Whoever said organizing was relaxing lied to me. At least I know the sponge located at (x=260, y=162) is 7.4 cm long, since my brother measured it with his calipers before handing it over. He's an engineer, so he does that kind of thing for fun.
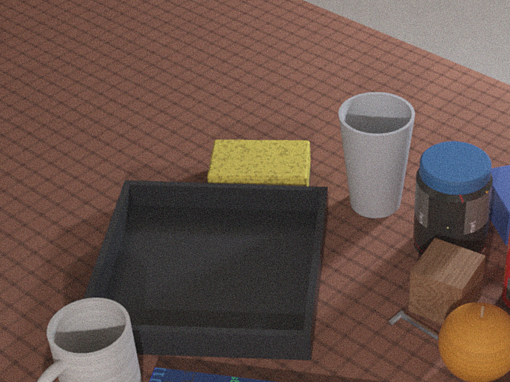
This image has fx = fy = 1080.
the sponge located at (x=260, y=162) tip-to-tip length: 7.4 cm
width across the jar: 5.1 cm
